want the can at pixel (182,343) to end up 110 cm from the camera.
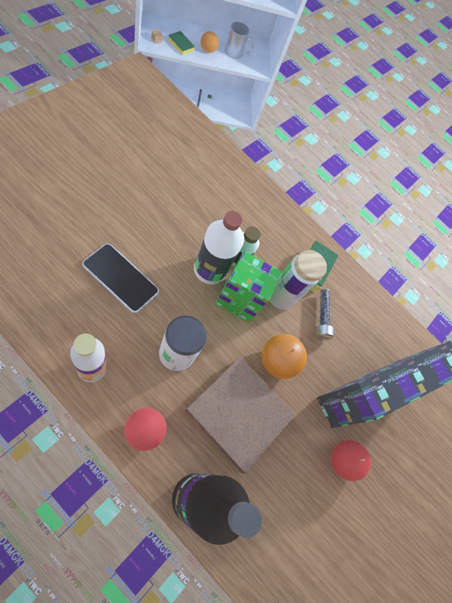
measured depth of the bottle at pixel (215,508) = 45 cm
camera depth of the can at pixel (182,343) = 62.7 cm
